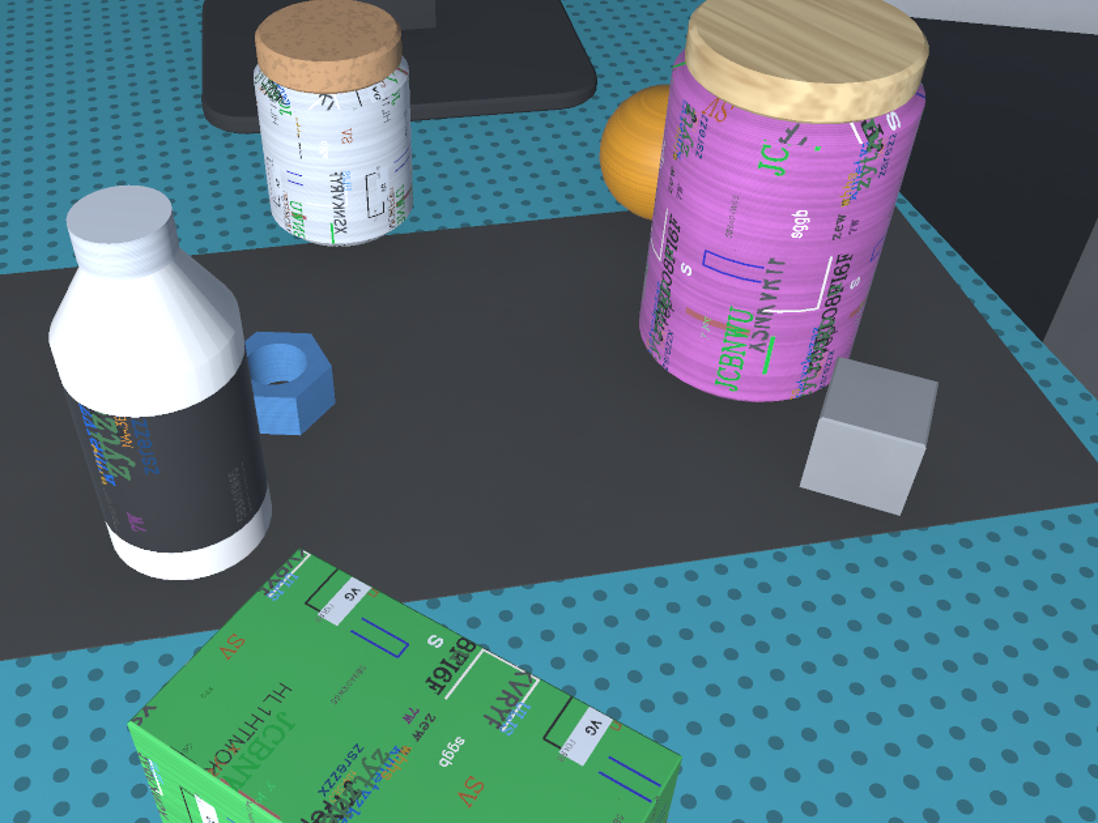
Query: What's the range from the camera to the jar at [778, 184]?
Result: around 405 mm
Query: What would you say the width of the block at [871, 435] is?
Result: around 37 mm
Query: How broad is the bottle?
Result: around 57 mm
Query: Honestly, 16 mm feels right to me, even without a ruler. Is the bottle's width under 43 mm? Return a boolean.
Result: false
